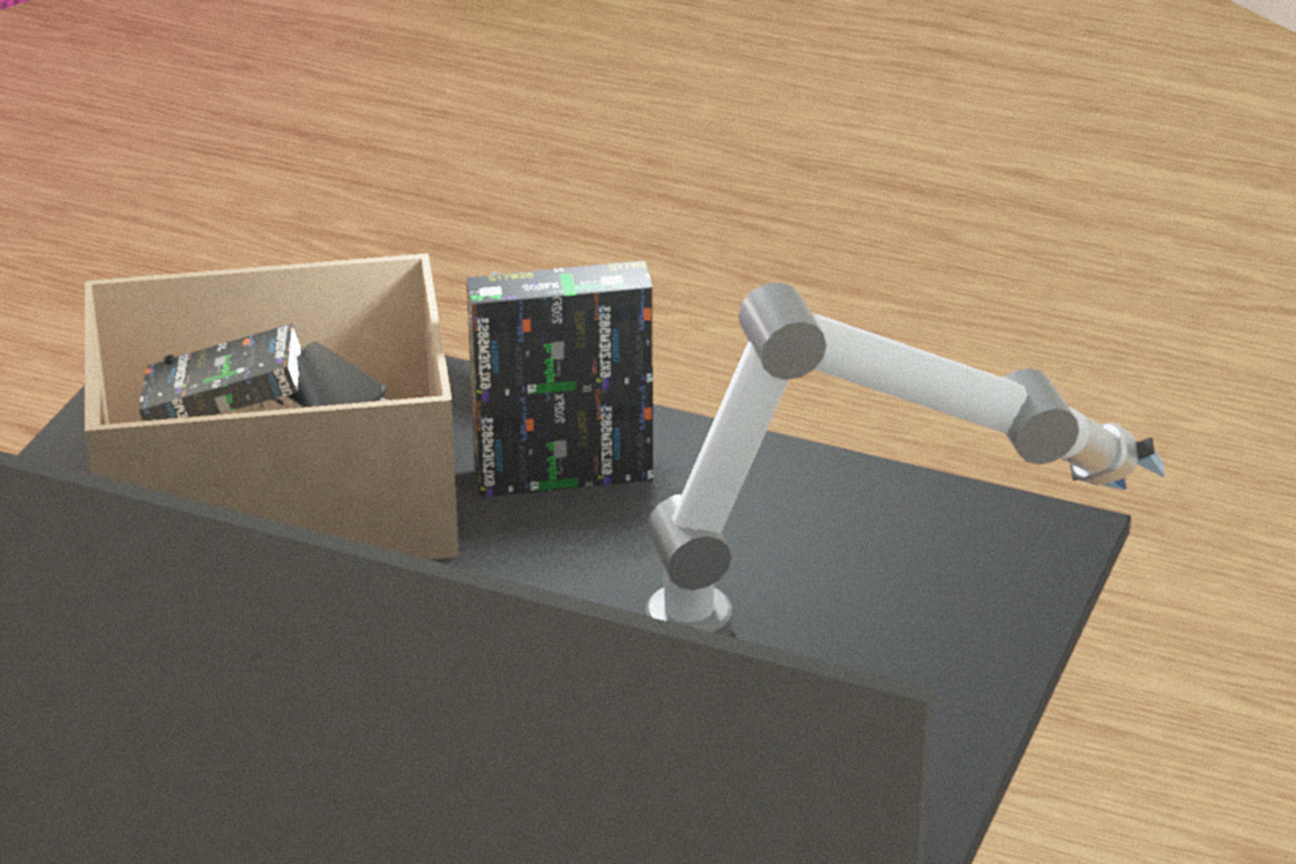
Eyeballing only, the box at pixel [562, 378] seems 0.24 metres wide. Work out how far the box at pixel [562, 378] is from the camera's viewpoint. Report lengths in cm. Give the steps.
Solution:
Real size ~ 20.9 cm
Edges: (472, 383), (652, 375)
Size in pixels = sqrt((652 - 472)**2 + (383 - 375)**2) = 180 px
Focal length ~ 3290 px
Distance = focal length * real size / size in pixels = 3290 * 20.9 / 180 = 382.0 cm
